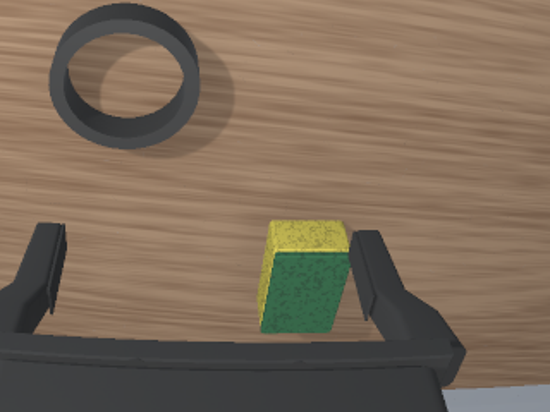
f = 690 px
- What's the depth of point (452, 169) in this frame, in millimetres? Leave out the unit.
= 520
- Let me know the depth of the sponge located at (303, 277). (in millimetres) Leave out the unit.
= 517
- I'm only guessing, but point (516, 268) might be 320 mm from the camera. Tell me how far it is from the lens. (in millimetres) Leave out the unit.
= 610
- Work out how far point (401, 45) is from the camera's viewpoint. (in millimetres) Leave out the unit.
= 444
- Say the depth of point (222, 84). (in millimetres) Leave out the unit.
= 446
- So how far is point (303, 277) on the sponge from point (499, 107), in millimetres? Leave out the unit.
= 192
